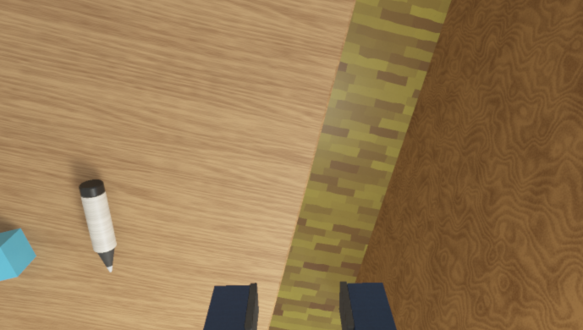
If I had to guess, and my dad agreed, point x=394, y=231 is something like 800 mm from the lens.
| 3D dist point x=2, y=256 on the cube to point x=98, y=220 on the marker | 81 mm |
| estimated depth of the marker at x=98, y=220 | 352 mm |
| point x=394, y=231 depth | 1073 mm |
